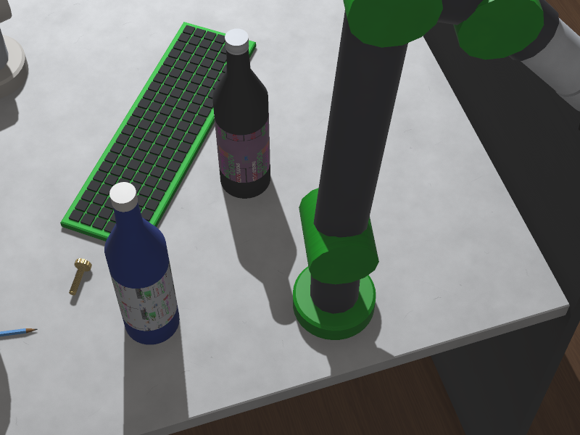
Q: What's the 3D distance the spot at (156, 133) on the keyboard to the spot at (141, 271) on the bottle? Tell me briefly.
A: My estimate is 0.39 metres.
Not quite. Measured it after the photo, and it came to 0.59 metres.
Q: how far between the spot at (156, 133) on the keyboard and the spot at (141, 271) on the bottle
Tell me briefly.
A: Straight line: 0.59 metres.
